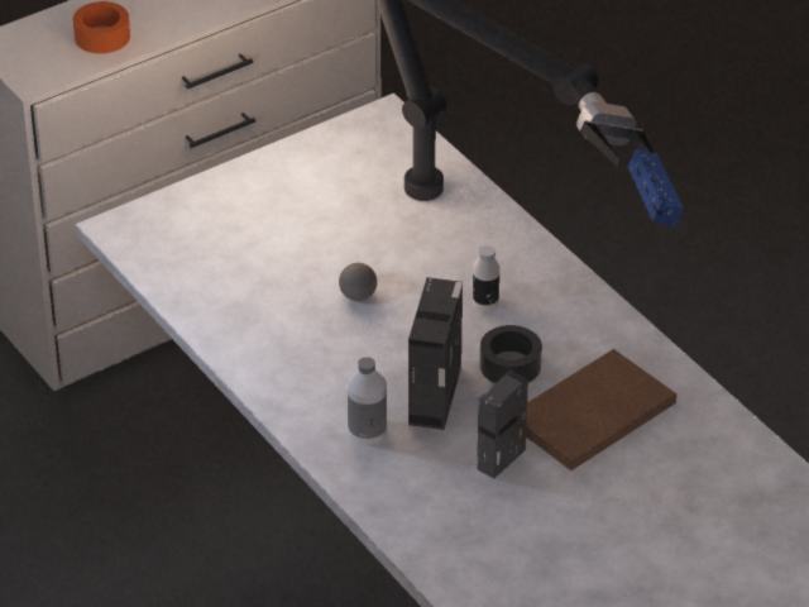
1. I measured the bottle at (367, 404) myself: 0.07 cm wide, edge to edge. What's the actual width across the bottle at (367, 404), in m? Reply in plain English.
Roughly 0.07m. The 0.07 cm figure must have the wrong number or unit.
